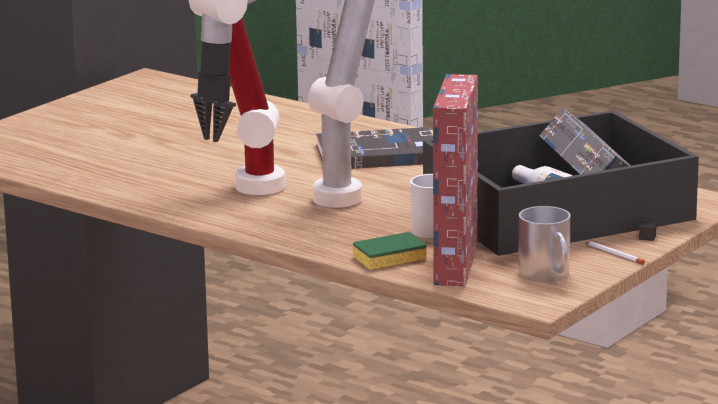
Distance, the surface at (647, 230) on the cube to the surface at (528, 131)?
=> 0.36 meters
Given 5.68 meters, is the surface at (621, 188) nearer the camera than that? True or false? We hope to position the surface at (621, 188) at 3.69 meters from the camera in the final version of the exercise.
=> true
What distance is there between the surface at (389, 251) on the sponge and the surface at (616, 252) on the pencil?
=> 0.39 meters
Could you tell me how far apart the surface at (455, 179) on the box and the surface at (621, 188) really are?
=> 0.4 meters
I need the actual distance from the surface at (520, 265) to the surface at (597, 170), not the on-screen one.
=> 0.31 meters
